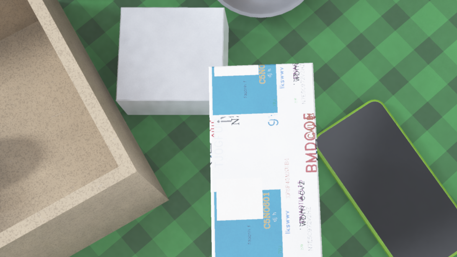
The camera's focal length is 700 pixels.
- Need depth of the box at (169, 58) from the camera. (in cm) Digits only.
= 54.6
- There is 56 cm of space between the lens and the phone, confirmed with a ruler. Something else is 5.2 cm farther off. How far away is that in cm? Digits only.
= 61.2
